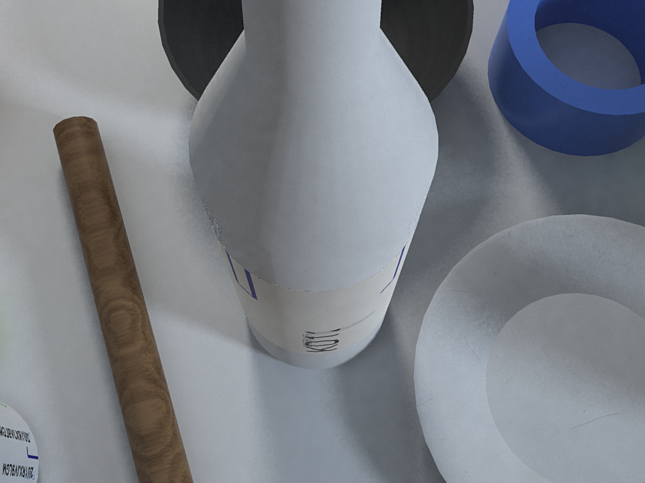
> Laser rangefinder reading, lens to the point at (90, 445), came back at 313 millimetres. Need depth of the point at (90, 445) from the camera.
313 millimetres
